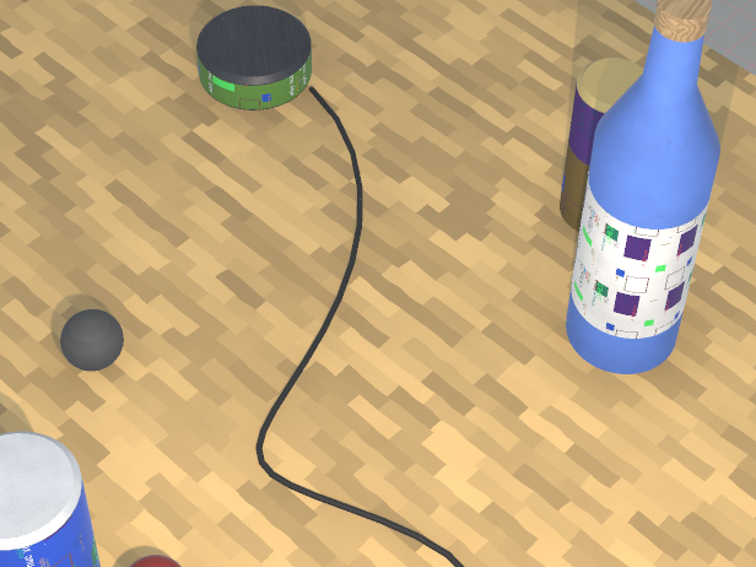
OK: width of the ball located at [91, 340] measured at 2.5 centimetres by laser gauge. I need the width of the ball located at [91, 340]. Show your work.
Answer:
Physical span = 2.5 cm (from the question)
There's nothing to calculate: the width is 2.5 cm.
